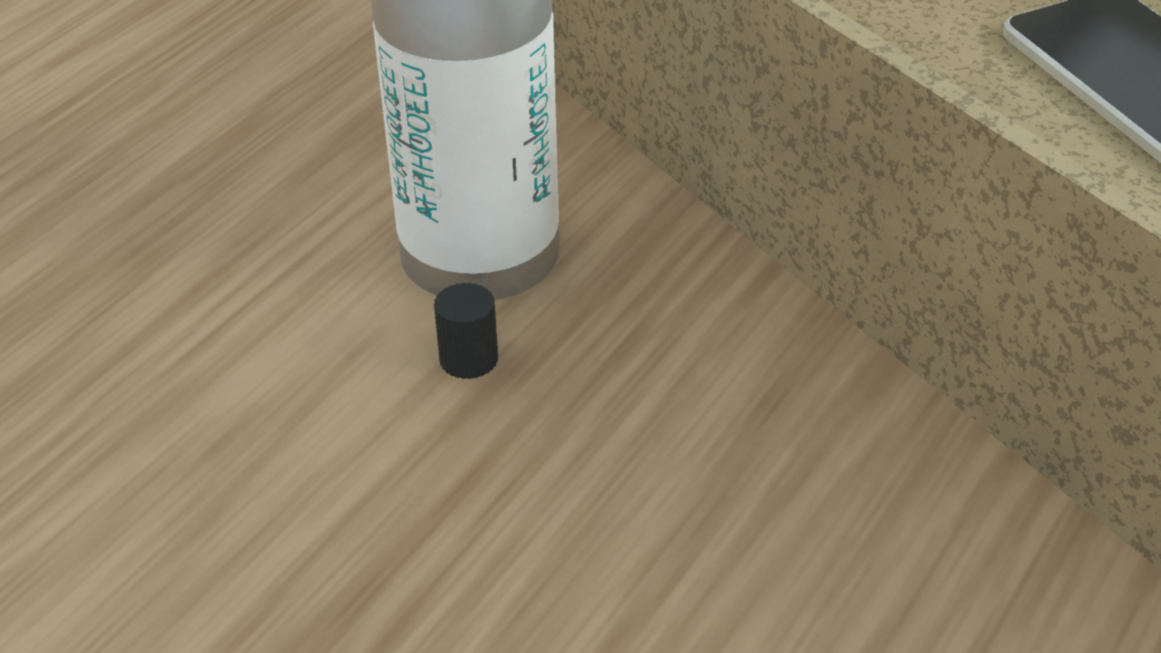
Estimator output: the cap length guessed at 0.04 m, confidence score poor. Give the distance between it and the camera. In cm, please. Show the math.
Actual span ≈ 3.6 cm
Edges: (463, 283), (469, 378)
Span in pixels = √((469 - 463)² + (378 - 283)²) = 95 px
Focal length ≈ 1620 px
Distance from the camera = focal length · actual span / span in pixels = 1620 · 3.6 / 95 = 61.4 cm
